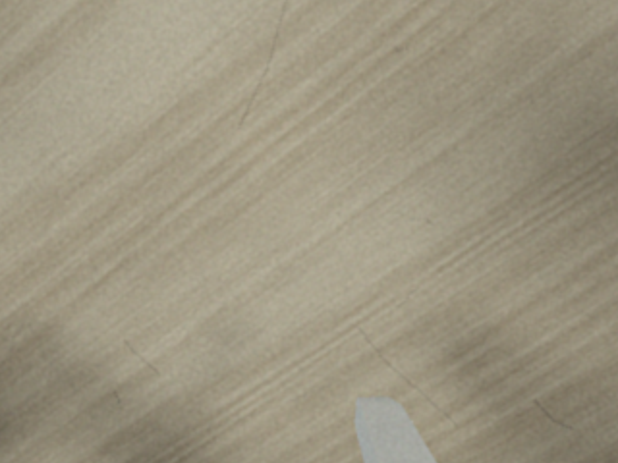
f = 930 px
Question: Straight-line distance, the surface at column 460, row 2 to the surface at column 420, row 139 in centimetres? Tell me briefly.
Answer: 1.9 centimetres or so.

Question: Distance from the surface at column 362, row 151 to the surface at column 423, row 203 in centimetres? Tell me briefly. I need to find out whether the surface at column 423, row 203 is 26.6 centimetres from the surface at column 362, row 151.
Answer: Roughly 1.3 centimetres.

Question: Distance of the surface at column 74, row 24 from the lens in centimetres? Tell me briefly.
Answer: Approximately 11.7 centimetres.

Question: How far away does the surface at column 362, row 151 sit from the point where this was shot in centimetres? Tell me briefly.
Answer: Estimated at 13.2 centimetres.

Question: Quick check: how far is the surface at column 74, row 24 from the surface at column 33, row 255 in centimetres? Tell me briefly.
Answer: It comes to 3.6 centimetres.

